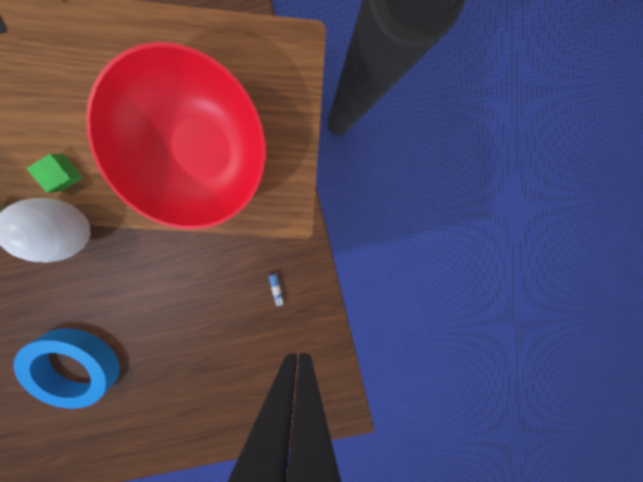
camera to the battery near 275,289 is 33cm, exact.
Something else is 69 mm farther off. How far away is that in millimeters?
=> That would be 399 mm.
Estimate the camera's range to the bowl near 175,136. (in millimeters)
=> The camera is 277 mm from the bowl near 175,136.
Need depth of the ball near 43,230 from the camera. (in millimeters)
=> 248 mm from the camera.
